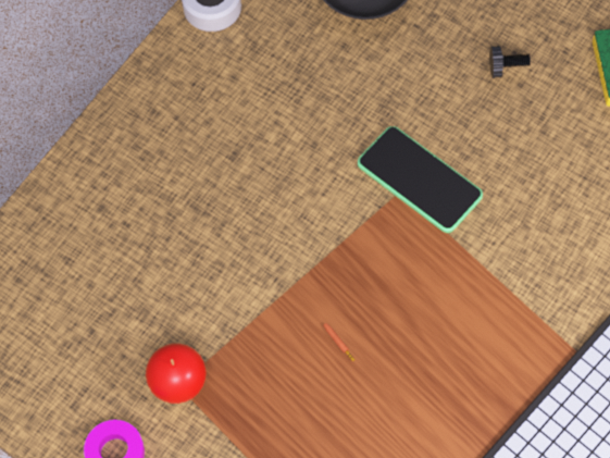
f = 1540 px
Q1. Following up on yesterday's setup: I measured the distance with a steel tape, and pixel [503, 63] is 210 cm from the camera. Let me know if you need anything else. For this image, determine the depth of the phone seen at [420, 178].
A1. The distance from the camera to the phone seen at [420, 178] is 204 cm.

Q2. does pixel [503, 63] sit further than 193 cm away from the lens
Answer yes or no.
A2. yes

